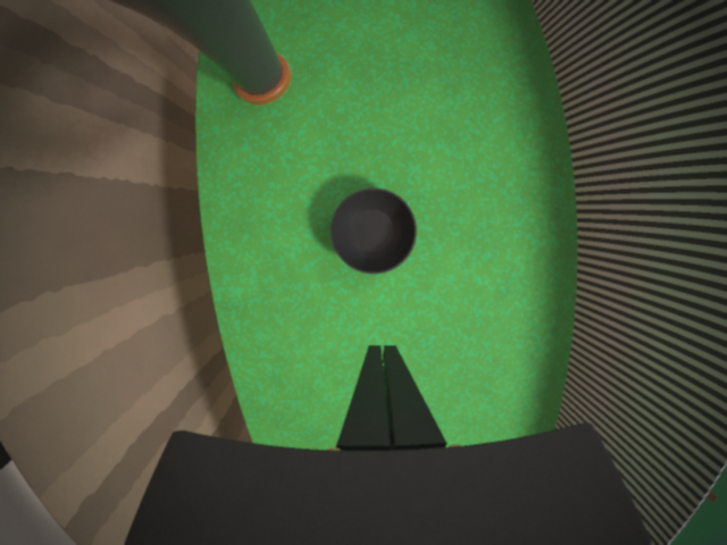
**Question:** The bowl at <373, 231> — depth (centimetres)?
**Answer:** Approx. 43.9 centimeters.

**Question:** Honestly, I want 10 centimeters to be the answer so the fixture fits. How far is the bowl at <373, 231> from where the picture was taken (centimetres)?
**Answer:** Approx. 43.9 centimeters.

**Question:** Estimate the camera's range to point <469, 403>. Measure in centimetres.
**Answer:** Approx. 50.1 centimeters.

